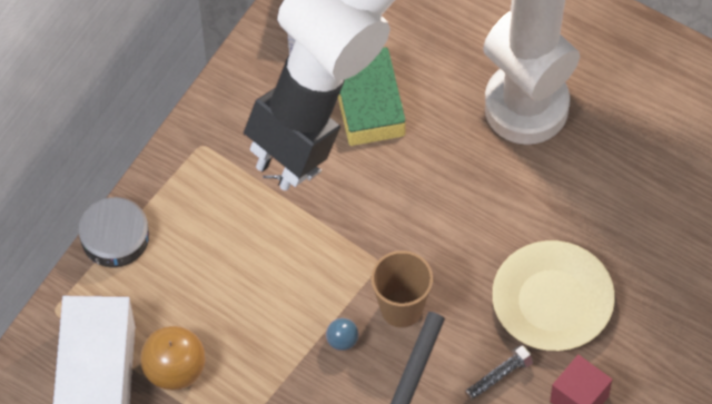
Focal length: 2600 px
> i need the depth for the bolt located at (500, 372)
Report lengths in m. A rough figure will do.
3.1 m
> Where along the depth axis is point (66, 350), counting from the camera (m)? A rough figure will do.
3.1 m
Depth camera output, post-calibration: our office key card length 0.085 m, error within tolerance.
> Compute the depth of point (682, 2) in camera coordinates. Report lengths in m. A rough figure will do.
4.5 m
